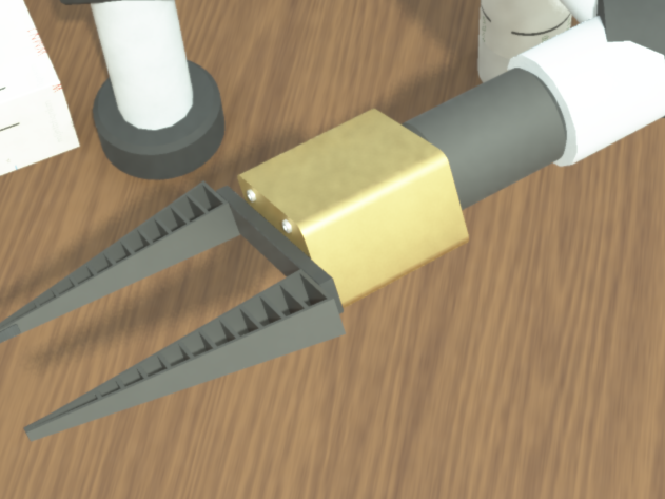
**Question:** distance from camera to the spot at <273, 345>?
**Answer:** 509 millimetres.

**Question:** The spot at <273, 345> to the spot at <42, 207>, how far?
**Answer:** 489 millimetres.

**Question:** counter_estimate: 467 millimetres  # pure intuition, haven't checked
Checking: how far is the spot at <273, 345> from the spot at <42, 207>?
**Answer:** 489 millimetres.

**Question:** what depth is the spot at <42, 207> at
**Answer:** 963 millimetres.

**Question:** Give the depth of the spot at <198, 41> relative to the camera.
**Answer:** 1040 millimetres.

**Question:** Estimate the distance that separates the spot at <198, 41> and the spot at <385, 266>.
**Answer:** 526 millimetres.

